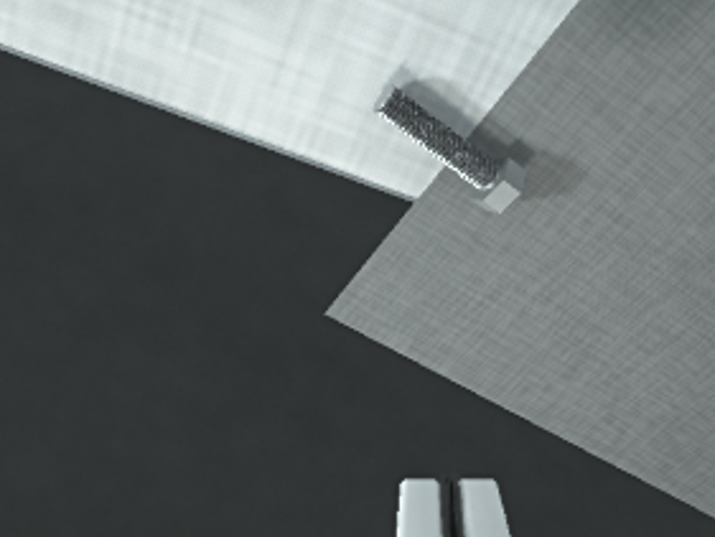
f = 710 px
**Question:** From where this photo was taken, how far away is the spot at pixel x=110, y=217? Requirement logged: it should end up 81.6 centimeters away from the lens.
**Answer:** Close to 69.9 centimeters.

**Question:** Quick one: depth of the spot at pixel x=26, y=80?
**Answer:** Close to 83.7 centimeters.

